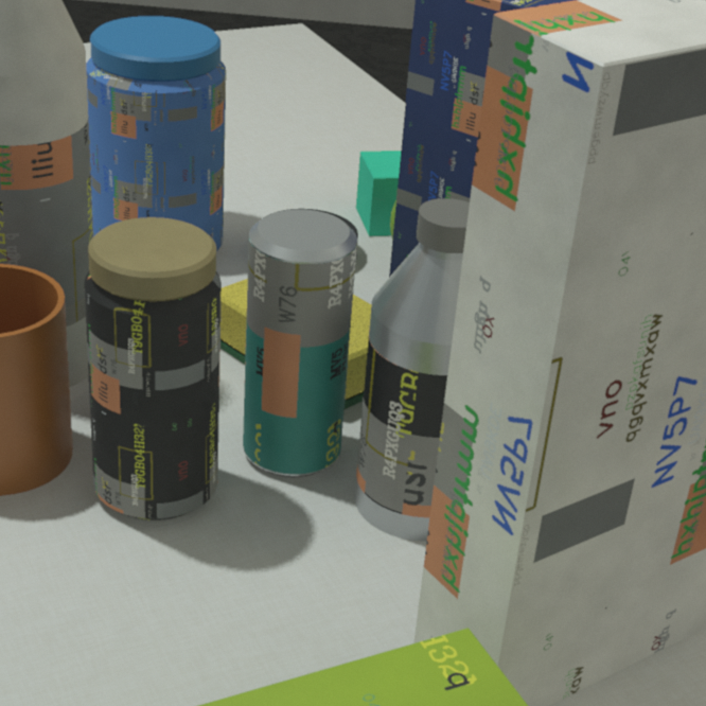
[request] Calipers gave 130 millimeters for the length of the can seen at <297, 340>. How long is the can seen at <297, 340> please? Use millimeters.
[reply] 130 millimeters.
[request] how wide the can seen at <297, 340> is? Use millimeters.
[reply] 48 millimeters.
